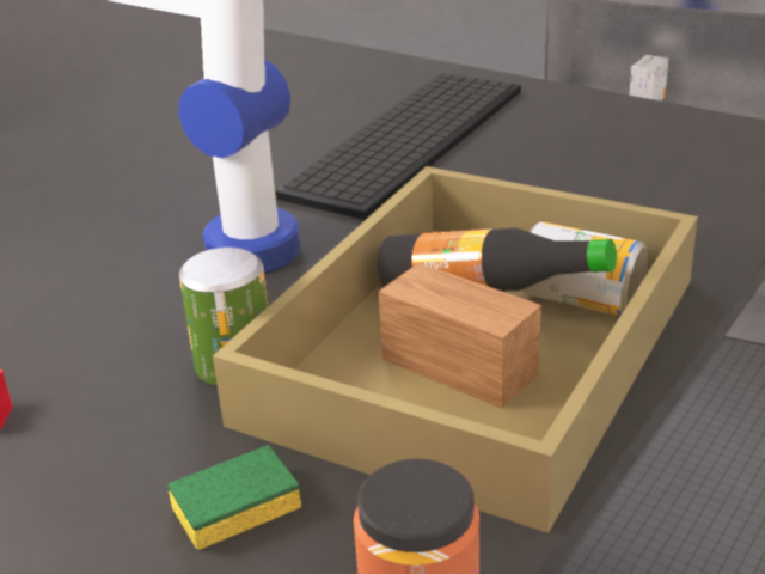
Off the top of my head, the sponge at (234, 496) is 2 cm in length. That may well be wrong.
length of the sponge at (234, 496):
9 cm
